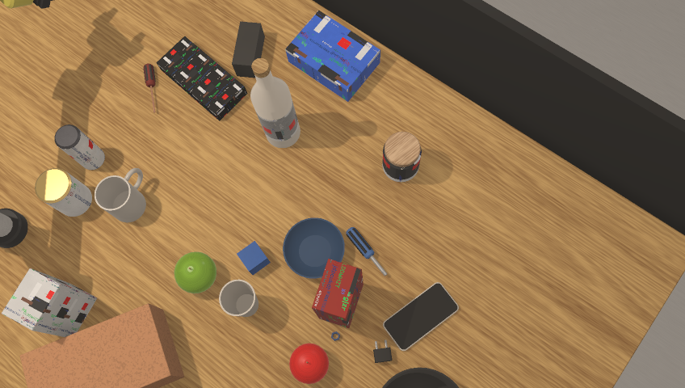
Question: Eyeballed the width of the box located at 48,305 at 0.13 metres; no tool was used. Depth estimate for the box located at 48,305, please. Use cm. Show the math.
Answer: Real span ≈ 9.9 cm
Edge pixels: (36, 330), (62, 280)
Apparent span = √((62 - 36)² + (330 - 280)²) = 56 px
Focal length ≈ 660 px
Distance = focal length · real span / apparent span = 660 · 9.9 / 56 = 116.7 cm
